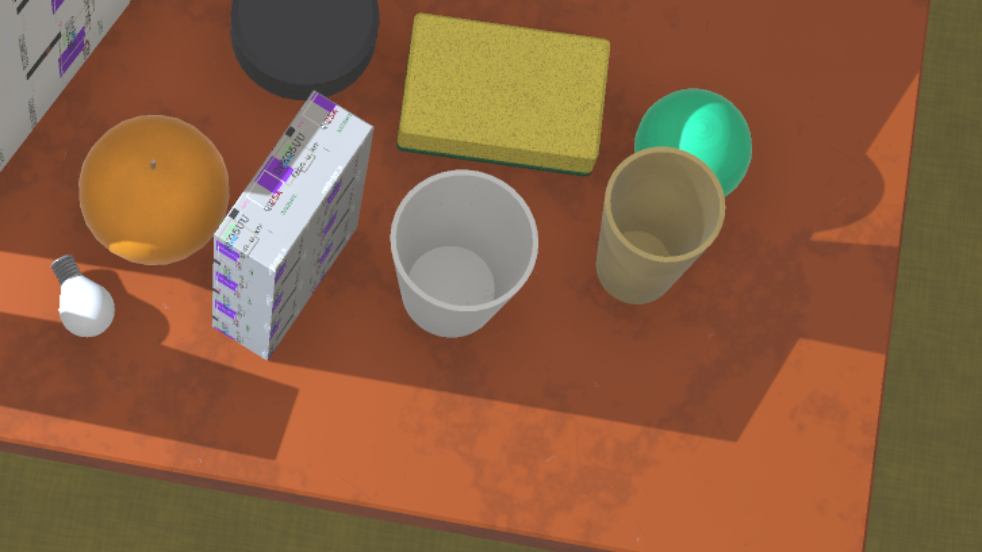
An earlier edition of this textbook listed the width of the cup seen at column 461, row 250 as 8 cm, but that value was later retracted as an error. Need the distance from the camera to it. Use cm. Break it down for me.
Real span ~ 8.6 cm
Edge pixels: (403, 302), (515, 190)
Span in the image = sqrt((515 - 403)**2 + (302 - 190)**2) = 158 px
Focal length ~ 2980 px
Depth = focal length * real span / span in the image = 2980 * 8.6 / 158 = 162.2 cm
